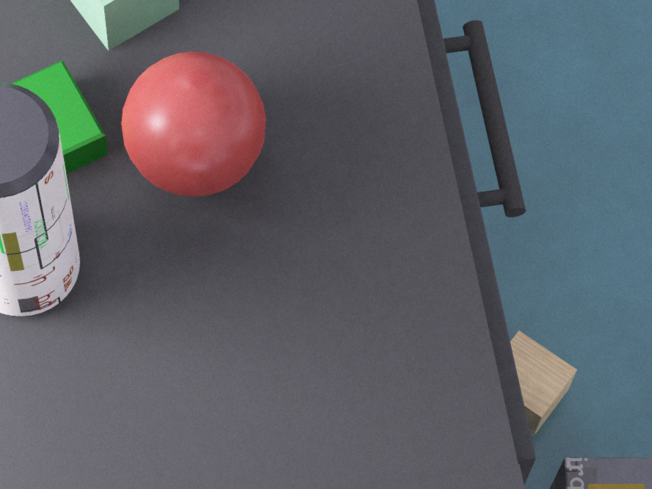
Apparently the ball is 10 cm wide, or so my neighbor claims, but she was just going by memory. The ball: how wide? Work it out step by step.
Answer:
Distance ~ 93.5 cm
Edges: (122, 124), (265, 124)
Size in the image = 265 - 122 = 143 px
Focal length ~ 2050 px
True size = distance * size in the image / focal length = 93.5 * 143 / 2050 = 6.5 cm
